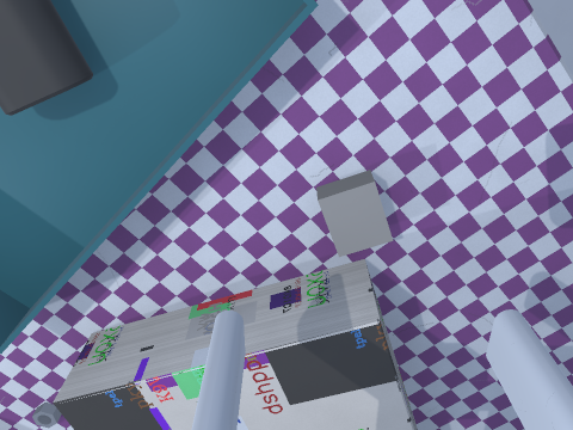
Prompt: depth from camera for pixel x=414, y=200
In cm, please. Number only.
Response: 21.8

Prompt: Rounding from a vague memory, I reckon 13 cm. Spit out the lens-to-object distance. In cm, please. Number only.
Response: 21.8

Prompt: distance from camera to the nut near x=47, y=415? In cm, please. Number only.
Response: 27.8

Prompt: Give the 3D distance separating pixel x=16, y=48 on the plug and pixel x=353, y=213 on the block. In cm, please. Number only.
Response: 14.3

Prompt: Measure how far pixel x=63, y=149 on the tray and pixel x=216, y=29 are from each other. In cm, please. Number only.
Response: 8.6

